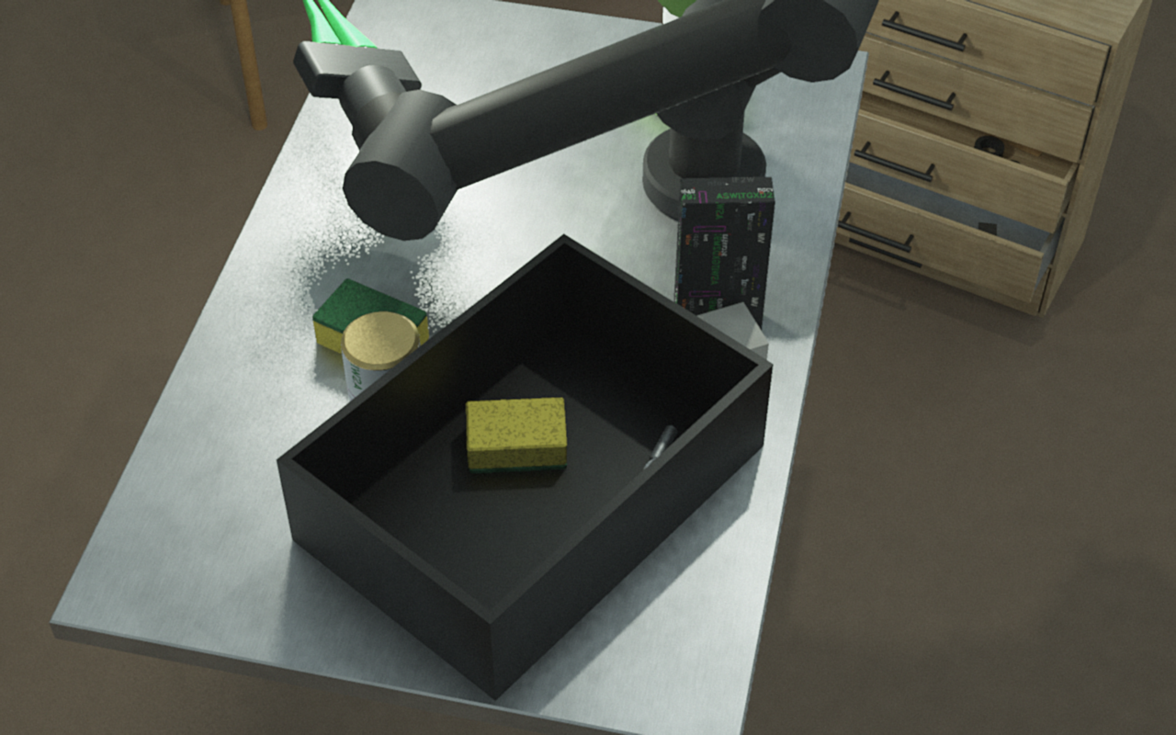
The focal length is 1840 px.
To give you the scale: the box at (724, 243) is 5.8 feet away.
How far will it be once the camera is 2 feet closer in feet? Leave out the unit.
3.8
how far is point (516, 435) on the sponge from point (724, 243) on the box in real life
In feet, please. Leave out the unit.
0.9
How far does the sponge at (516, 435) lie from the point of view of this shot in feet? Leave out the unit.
5.7
